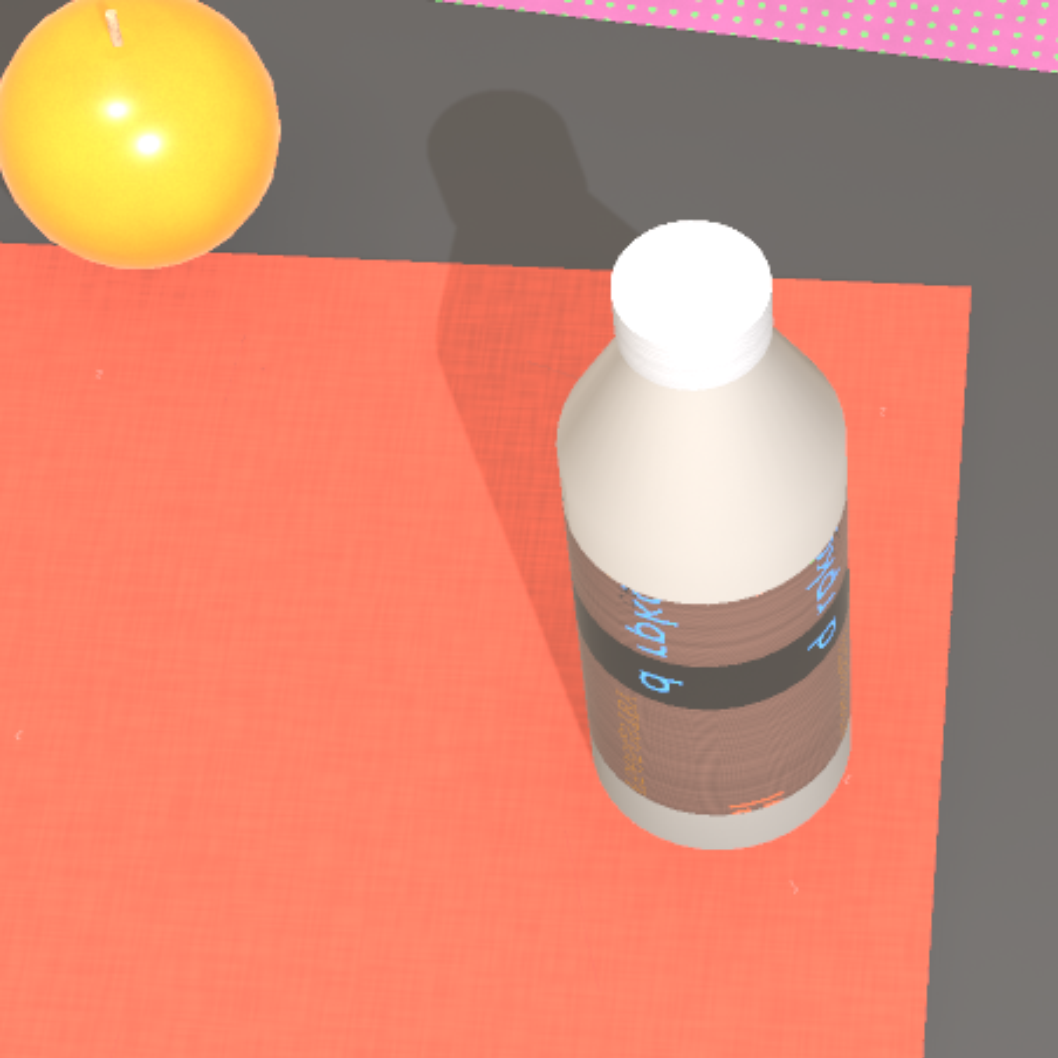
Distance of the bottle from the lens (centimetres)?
80.2
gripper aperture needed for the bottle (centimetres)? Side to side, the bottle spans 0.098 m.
9.8
